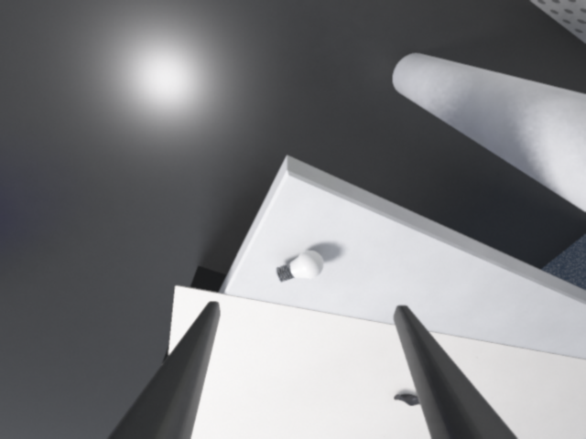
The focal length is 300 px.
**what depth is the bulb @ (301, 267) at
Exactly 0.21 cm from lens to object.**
It looks closer to 0.207m, so I'd double-check that 0.21 cm.

